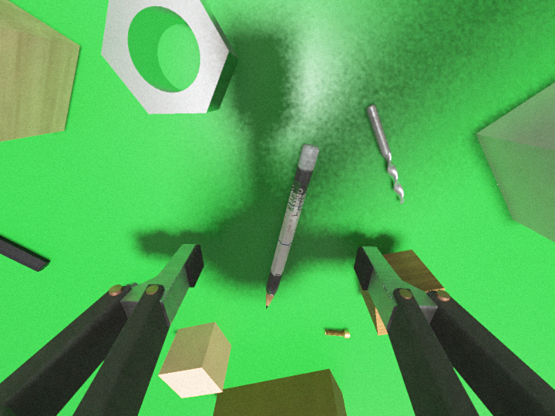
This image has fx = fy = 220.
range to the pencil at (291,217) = 12 cm
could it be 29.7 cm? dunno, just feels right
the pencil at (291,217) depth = 12 cm
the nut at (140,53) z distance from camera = 8.2 cm
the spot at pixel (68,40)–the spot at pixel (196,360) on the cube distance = 18.4 cm
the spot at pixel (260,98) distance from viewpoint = 10 cm
